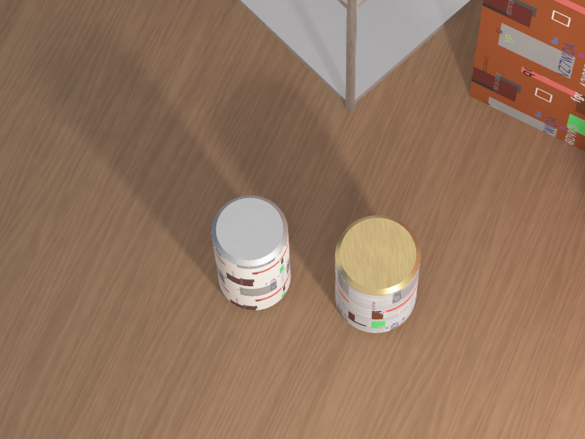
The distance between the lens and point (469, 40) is 1.91 m.
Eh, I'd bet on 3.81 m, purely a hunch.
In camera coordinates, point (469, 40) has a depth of 1.91 m.
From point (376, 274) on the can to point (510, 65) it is 0.24 m.
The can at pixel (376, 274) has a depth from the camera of 1.7 m.
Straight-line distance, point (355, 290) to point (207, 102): 0.29 m.
